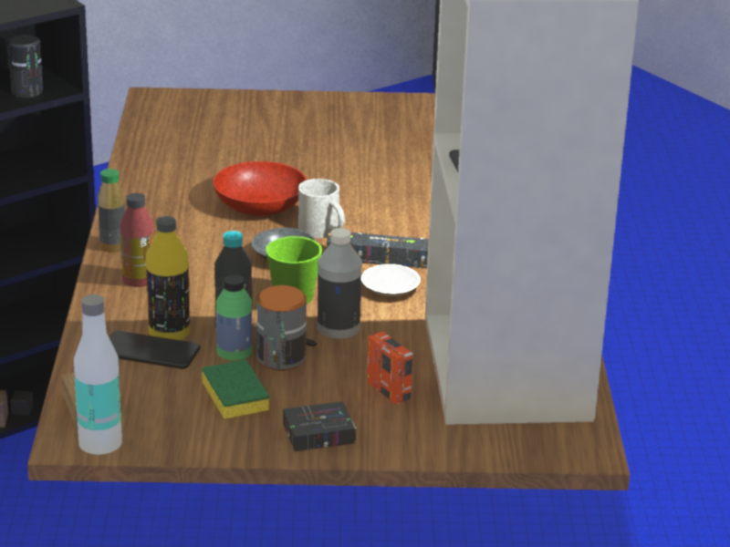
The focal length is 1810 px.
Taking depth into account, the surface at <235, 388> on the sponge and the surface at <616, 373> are 2.02 m apart.
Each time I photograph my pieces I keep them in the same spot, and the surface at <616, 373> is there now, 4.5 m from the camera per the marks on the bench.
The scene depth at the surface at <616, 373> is 4.5 m.
